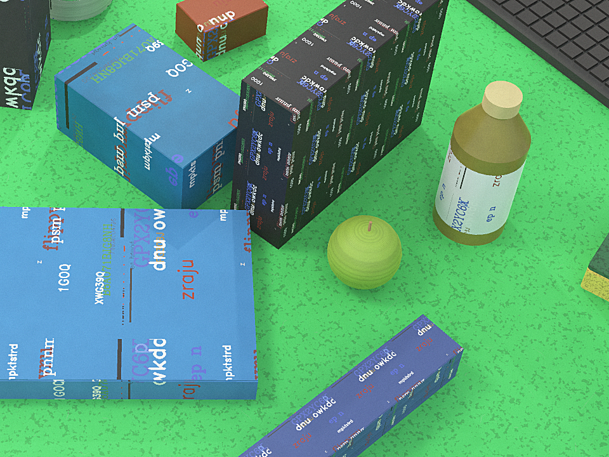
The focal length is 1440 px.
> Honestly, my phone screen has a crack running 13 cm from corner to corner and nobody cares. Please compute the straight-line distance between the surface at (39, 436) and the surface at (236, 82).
~41.3 cm
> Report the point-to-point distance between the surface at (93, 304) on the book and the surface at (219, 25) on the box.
~33 cm
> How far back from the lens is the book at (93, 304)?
~111.9 cm
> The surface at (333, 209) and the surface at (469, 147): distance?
~14.6 cm
